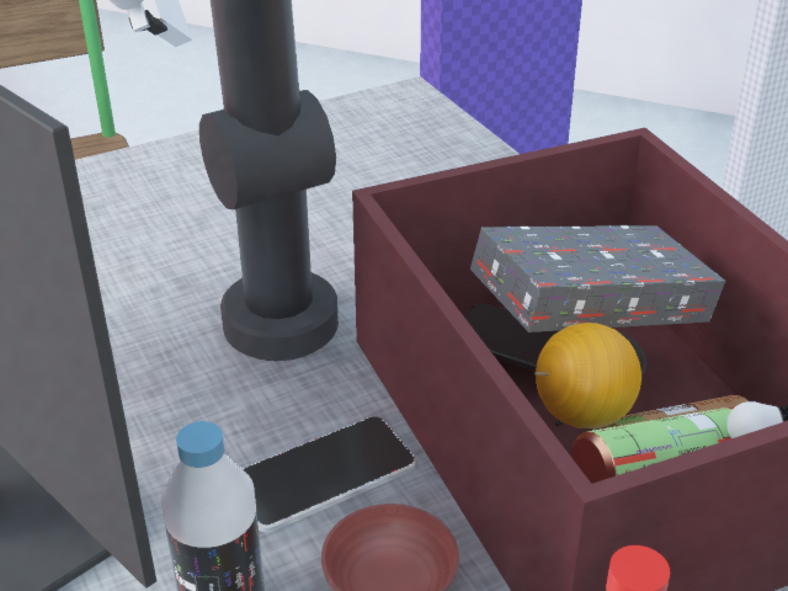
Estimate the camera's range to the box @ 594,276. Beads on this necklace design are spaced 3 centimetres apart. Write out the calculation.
Actual size: about 19.7 cm
Endpoints: (480, 279), (720, 277)
Size in pixels = sqrt((720 - 480)^2 + (279 - 277)^2) = 240 px
Focal length: about 1130 px
Distance from the camera = focal length * actual size / size in pixels = 1130 * 19.7 / 240 = 92.8 cm
